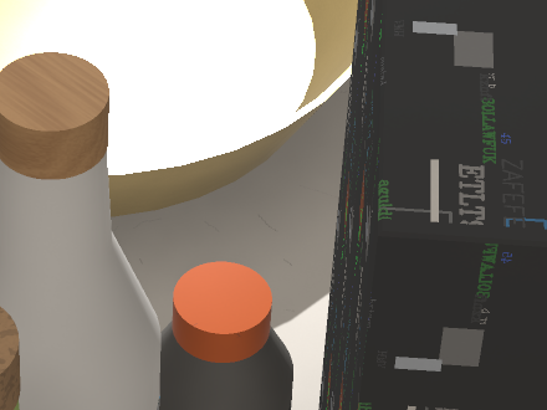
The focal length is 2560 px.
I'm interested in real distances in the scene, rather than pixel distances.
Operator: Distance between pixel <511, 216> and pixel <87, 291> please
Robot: ~183 millimeters
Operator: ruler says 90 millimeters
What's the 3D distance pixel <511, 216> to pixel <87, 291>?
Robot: 90 millimeters
